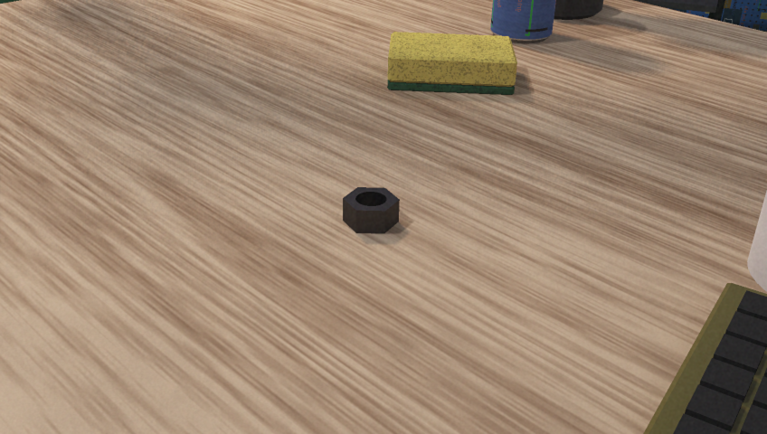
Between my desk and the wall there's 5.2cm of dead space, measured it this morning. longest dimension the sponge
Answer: 9.1cm
